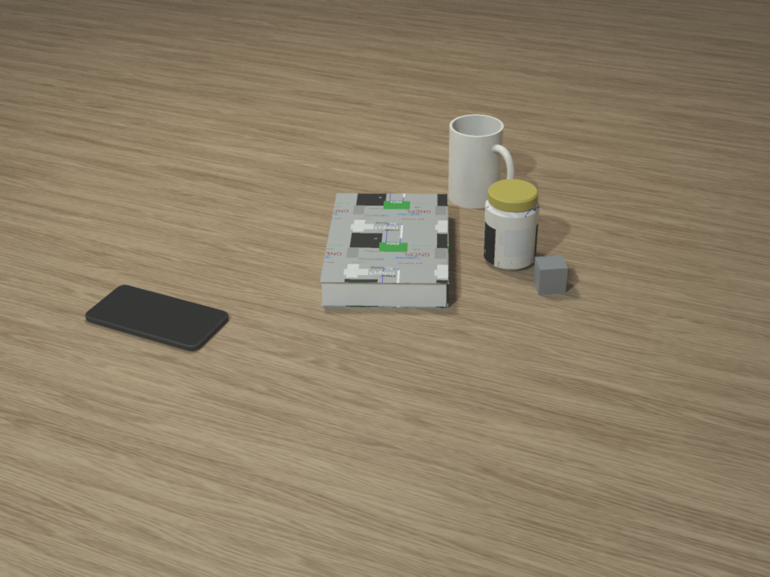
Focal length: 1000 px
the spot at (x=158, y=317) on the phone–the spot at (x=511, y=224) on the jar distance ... 41.8cm.
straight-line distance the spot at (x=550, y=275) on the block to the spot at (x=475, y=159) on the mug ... 22.5cm.
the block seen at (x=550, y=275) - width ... 3.7cm.
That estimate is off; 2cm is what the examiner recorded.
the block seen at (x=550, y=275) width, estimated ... 2cm.
